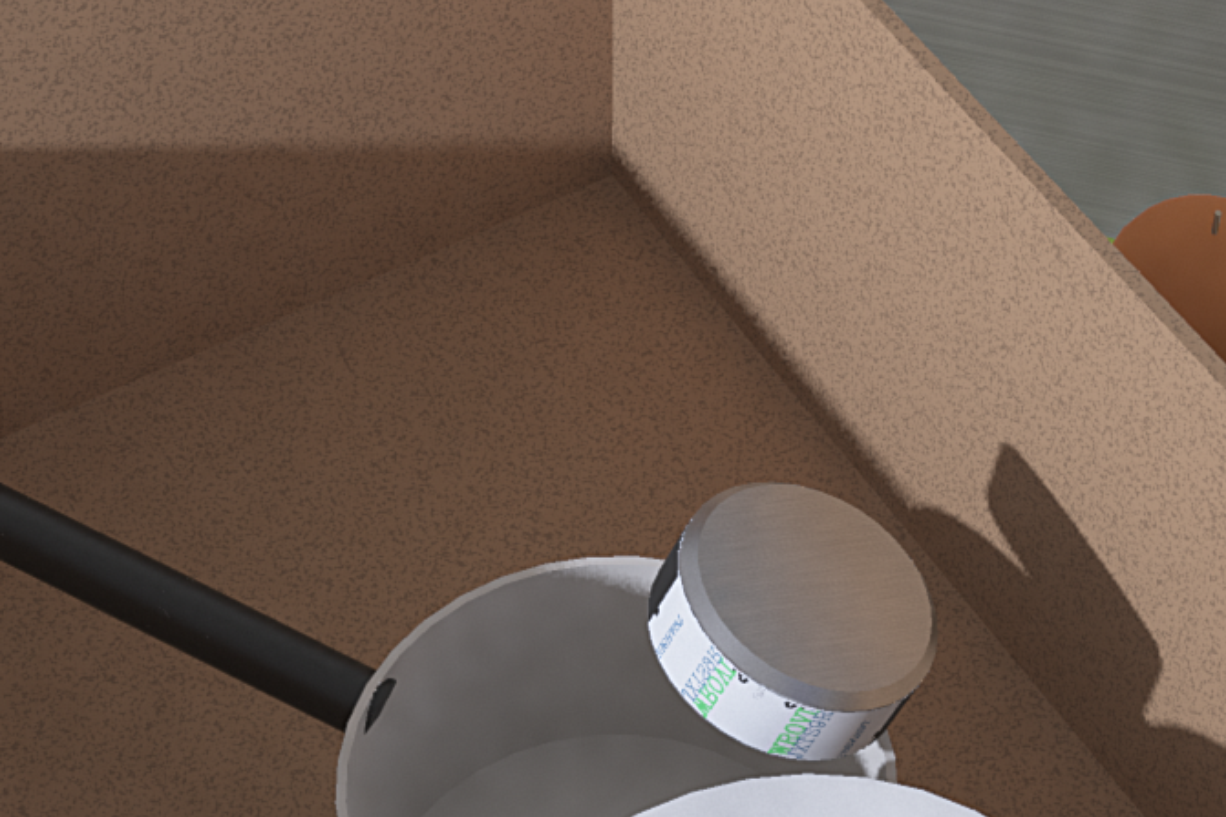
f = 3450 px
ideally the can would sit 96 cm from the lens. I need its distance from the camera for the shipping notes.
Looks like 102.7 cm.
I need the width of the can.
Somewhere near 8.3 cm.
